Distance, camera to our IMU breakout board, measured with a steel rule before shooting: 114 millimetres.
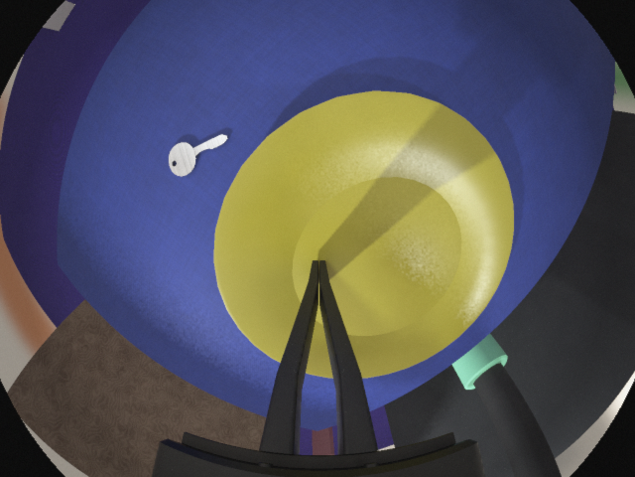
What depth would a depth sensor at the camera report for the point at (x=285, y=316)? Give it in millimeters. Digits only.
158

